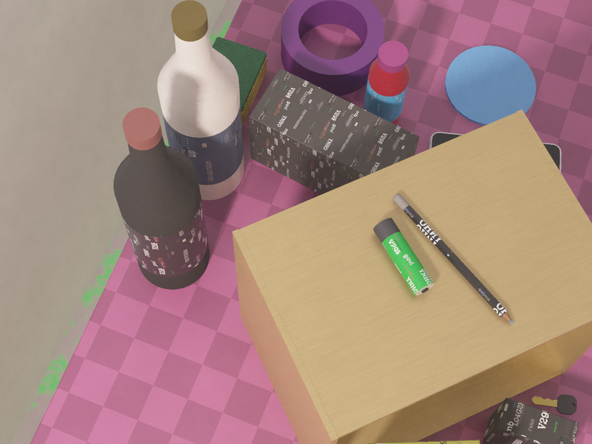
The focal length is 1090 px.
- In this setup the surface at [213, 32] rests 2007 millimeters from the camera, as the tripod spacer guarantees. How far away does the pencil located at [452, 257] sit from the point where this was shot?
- 888 millimeters
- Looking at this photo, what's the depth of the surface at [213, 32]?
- 2007 millimeters
